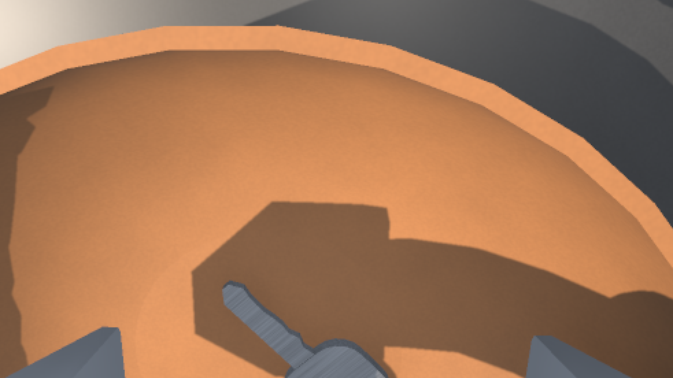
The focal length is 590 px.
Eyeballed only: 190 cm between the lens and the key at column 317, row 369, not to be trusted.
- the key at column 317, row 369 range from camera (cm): 14.2
